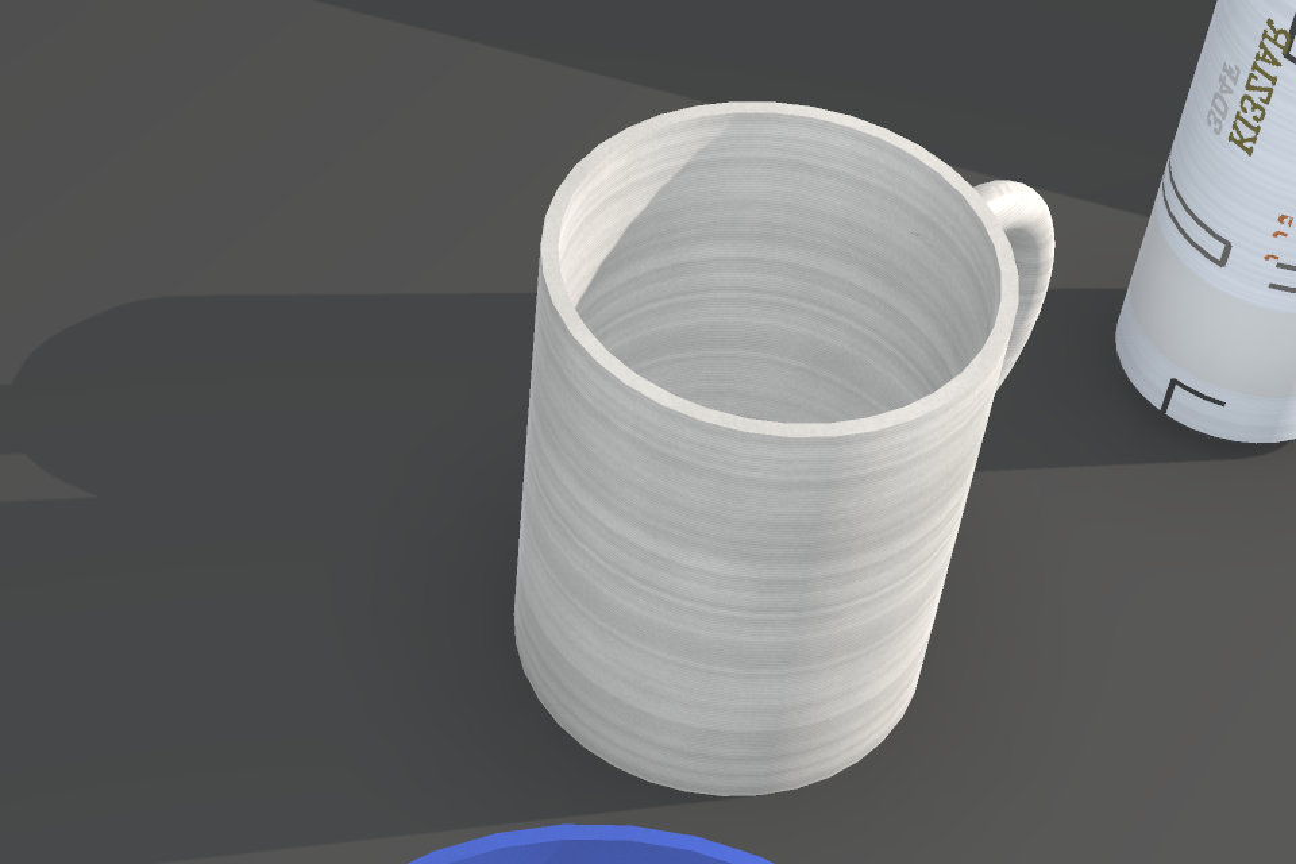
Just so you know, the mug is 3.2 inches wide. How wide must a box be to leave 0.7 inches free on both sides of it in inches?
4.6

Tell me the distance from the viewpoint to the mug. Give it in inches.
17.1

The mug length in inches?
5.2

